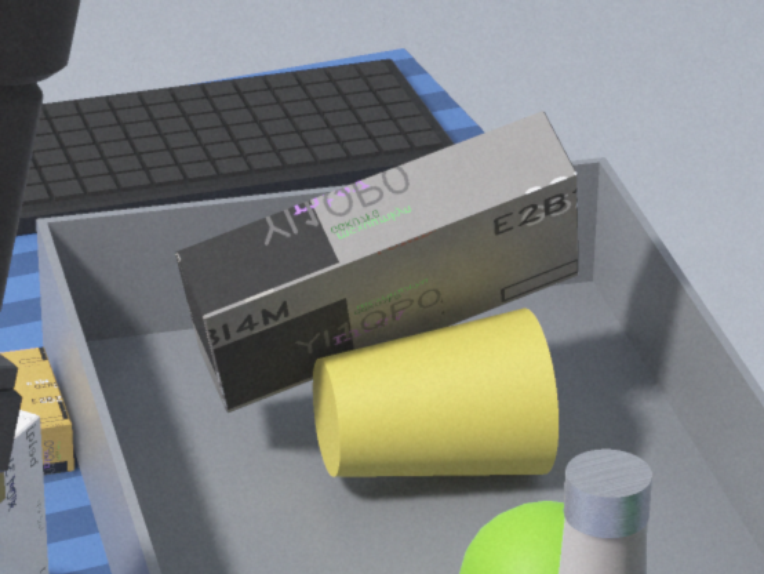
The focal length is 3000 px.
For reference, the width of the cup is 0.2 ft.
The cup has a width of 0.2 ft.
